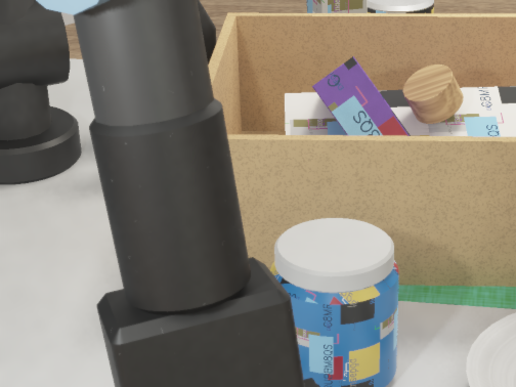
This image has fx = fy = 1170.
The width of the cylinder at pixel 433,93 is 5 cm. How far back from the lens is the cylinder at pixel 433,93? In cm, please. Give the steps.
Real size ≈ 5.0 cm (from the question)
Edges: (409, 106), (457, 82)
Size in the image = √((457 − 409)² + (106 − 82)²) = 54 px
Depth = focal length × real size ÷ size in the image = 1170 × 5.0 ÷ 54 = 108.3 cm
